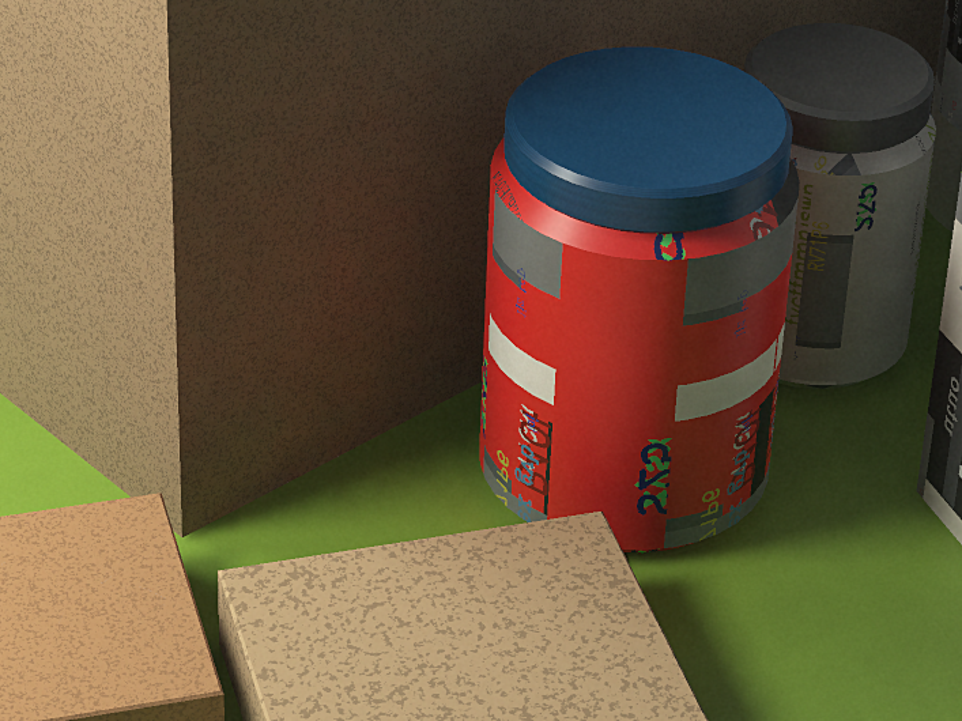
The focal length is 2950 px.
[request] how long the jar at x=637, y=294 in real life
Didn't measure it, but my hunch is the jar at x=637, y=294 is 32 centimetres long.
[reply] About 14 centimetres.
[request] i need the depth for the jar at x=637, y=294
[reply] Its depth is about 82 centimetres.
